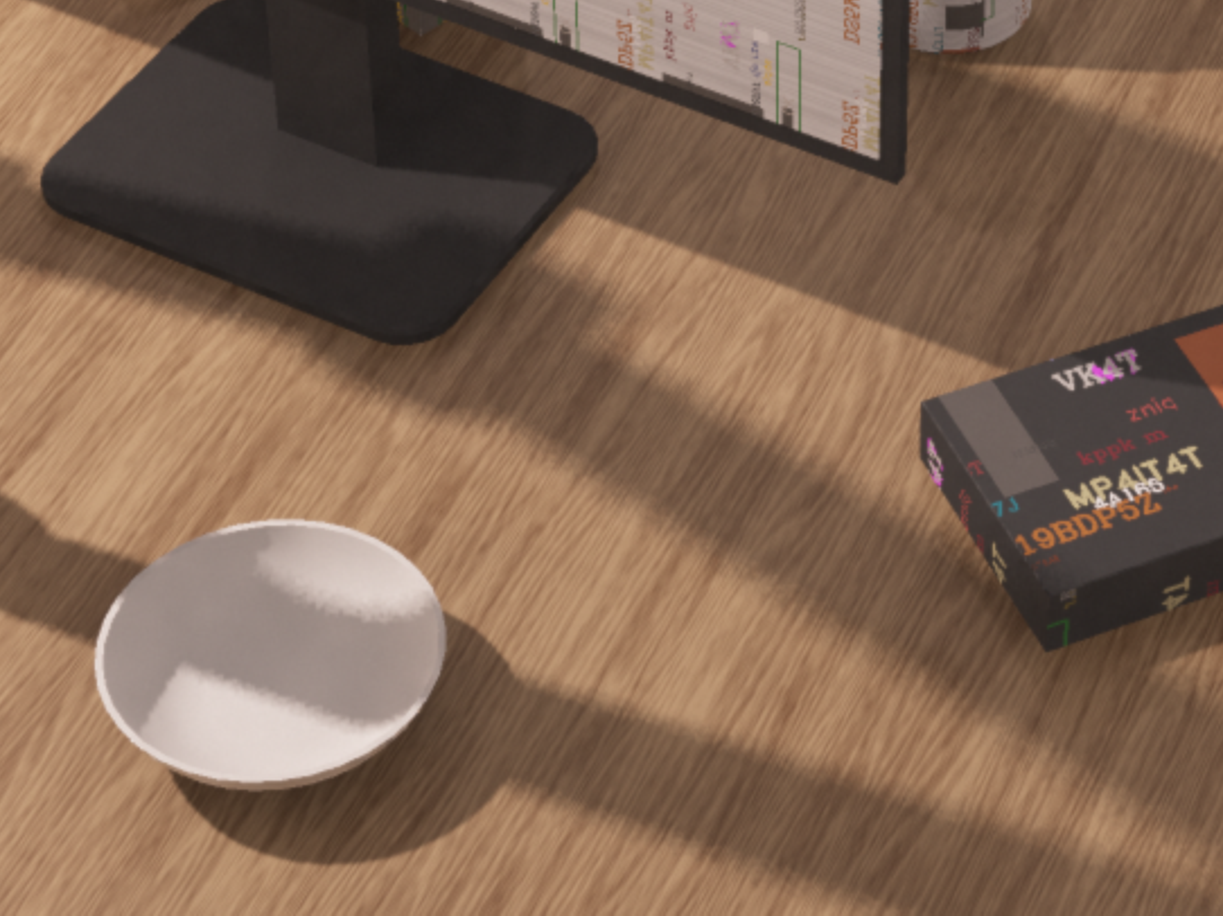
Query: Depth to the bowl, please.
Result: 180 cm.
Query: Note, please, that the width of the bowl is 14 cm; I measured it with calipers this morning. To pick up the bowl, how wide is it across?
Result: 14 cm.
